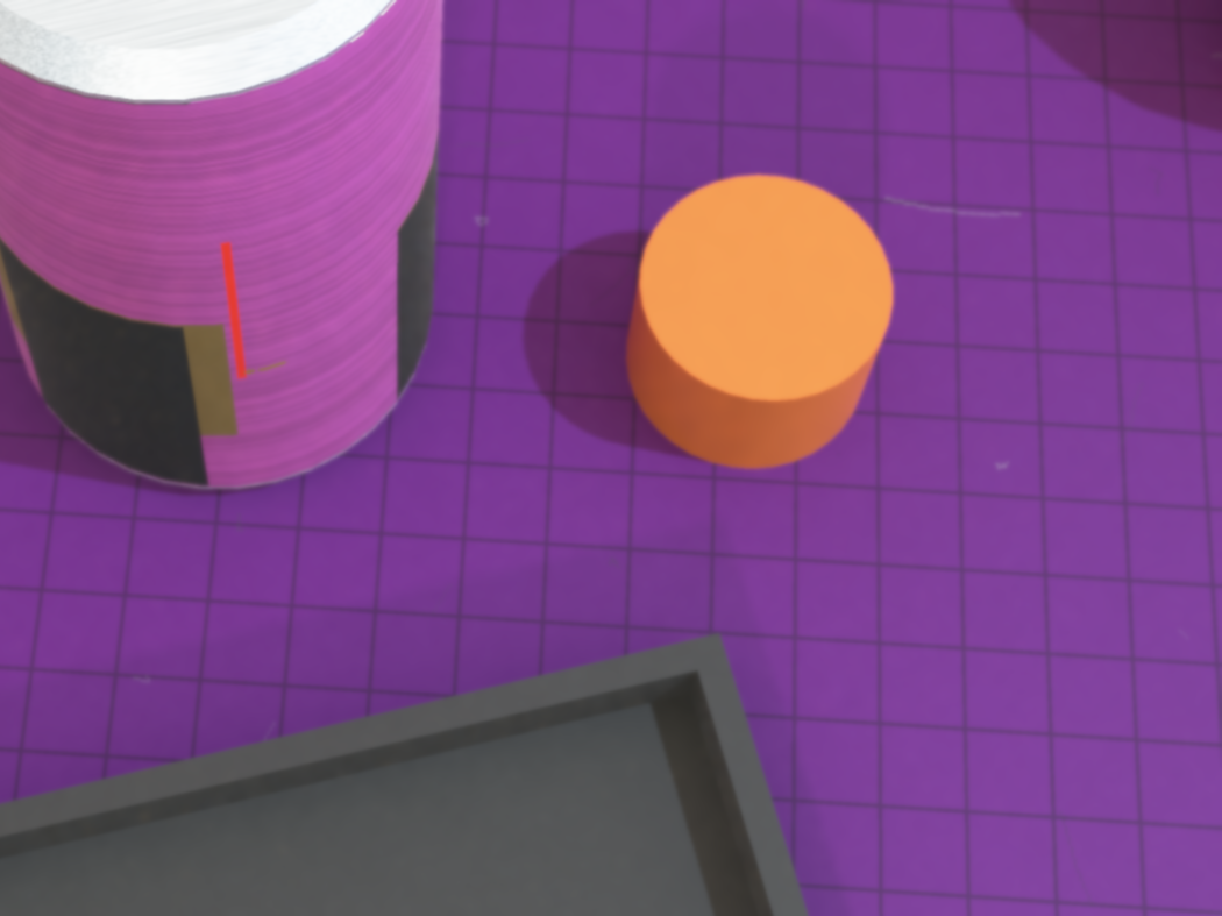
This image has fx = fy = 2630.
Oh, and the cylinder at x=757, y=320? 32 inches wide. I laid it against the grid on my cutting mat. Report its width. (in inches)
That 32 inches doesn't fit this picture. I'd estimate 1.5 inches.
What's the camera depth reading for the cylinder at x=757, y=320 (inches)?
15.4 inches.
